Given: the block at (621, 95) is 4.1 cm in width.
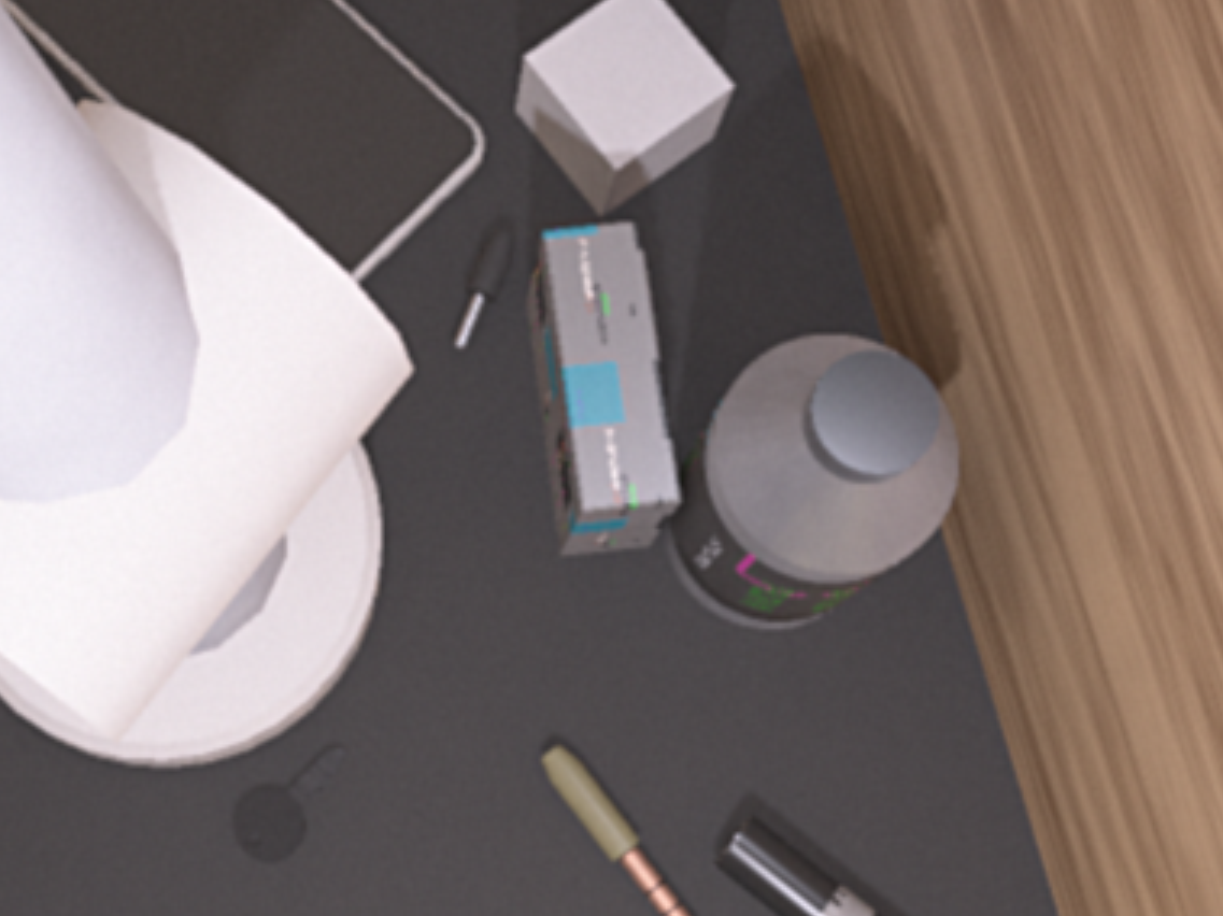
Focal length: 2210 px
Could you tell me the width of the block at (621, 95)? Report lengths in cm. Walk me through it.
True size ≈ 4.1 cm (from the question)
No estimate is needed, so the answer is 4.1 cm.
